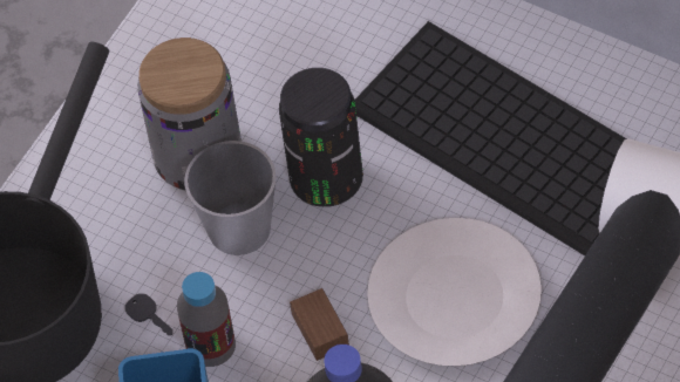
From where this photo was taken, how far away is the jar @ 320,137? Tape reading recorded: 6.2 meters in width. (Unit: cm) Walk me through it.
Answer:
6.2 meters can't be right, so I'll go by the picture.
True span ≈ 7.0 cm
Endpoints: (284, 142), (357, 131)
Span in pixels = √((357 − 284)² + (142 − 131)²) = 74 px
Focal length ≈ 2940 px
Distance from the camera = focal length × true span / span in pixels = 2940 × 7.0 / 74 = 278.1 cm
